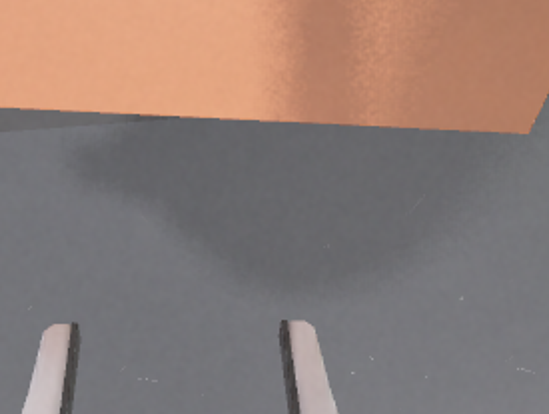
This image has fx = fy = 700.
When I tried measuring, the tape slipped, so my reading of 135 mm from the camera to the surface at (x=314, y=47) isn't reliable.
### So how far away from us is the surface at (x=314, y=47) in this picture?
144 mm.

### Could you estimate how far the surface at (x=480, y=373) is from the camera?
316 mm.

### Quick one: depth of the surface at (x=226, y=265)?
250 mm.

